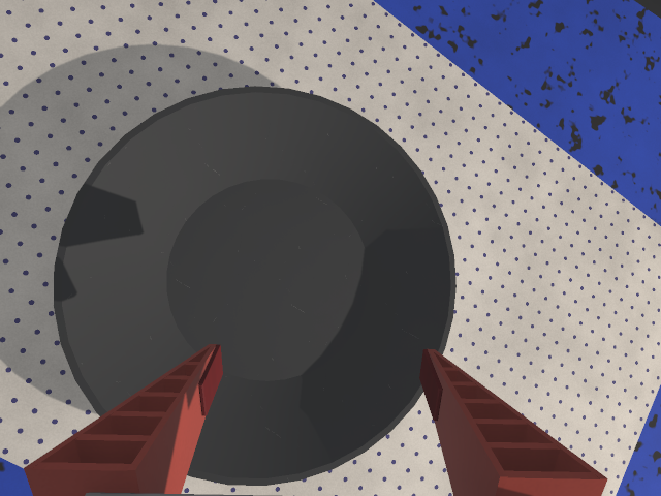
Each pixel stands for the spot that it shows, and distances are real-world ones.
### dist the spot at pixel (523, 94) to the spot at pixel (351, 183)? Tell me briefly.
Around 5 in.

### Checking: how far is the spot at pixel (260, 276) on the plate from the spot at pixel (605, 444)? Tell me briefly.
Roughly 9 in in a straight line.

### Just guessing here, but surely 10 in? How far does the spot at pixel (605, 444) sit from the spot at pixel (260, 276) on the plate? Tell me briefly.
Looks like 9 in.

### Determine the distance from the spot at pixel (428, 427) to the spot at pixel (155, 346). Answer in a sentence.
I'd say 6 in.

